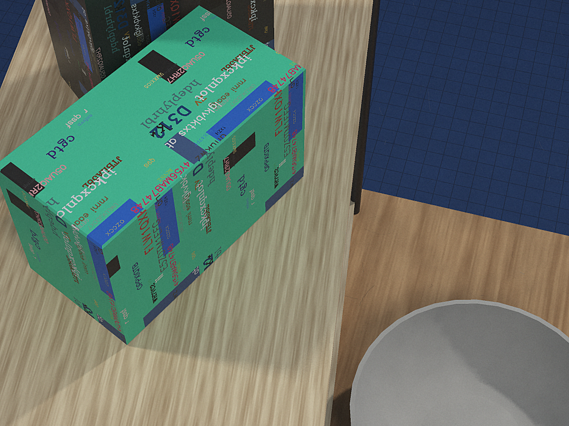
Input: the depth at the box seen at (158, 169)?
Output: 40.6 cm
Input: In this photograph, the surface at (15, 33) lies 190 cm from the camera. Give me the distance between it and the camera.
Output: 190 cm
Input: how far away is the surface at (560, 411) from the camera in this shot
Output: 61.3 cm
